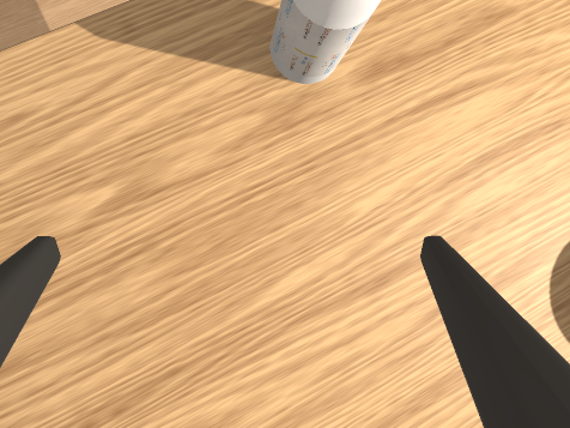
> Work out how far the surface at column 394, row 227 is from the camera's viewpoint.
It's 332 mm away.
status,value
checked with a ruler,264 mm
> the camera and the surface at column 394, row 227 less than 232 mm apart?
No
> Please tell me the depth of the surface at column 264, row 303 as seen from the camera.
The depth is 250 mm.
